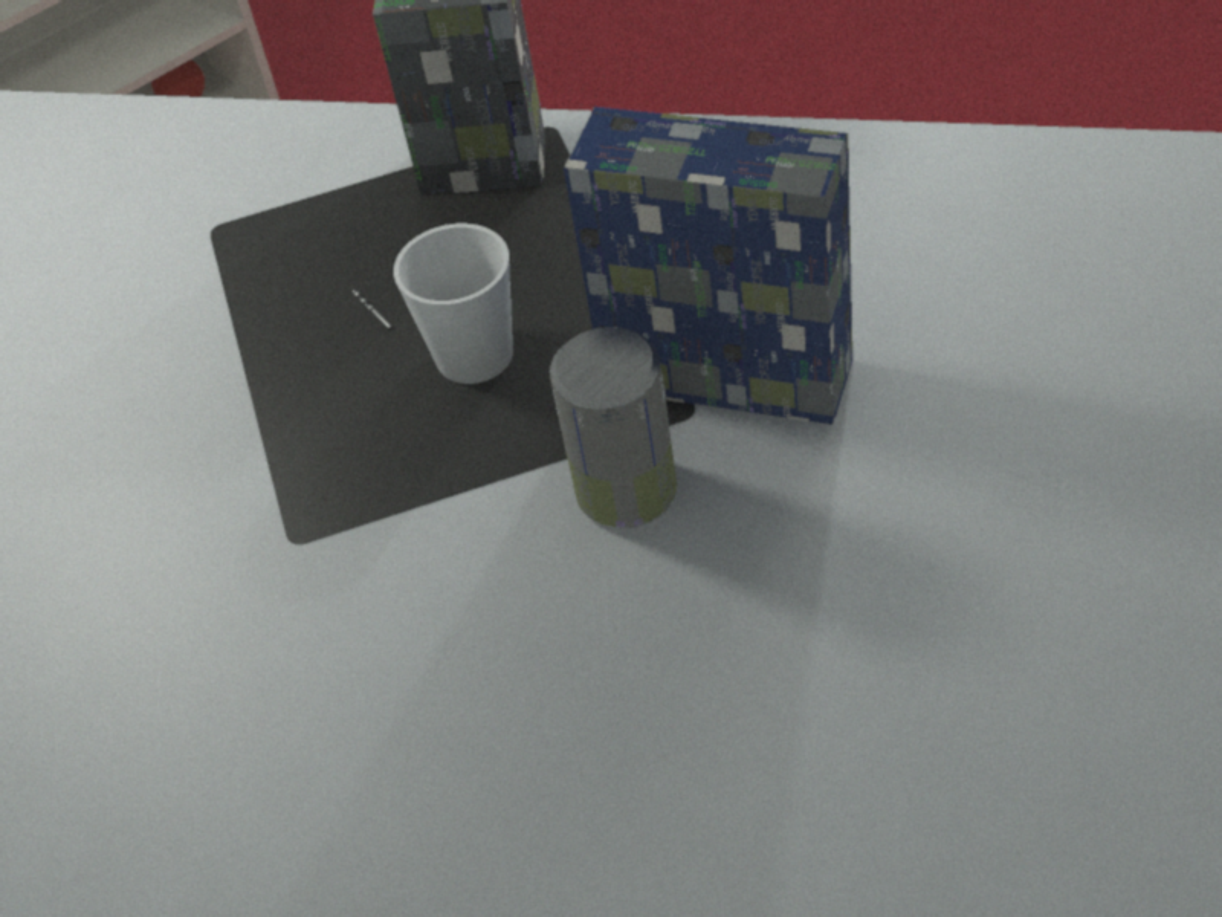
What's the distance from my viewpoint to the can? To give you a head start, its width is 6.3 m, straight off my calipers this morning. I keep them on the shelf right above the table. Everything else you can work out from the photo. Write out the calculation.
6.3 m can't be right, so I'll go by the picture.
Actual size ≈ 6.3 cm
Edge pixels: (564, 438), (666, 417)
Apparent size = √((666 - 564)² + (438 - 417)²) = 104 px
Focal length ≈ 1750 px
Depth = focal length · actual size / apparent size = 1750 · 6.3 / 104 = 106.0 cm
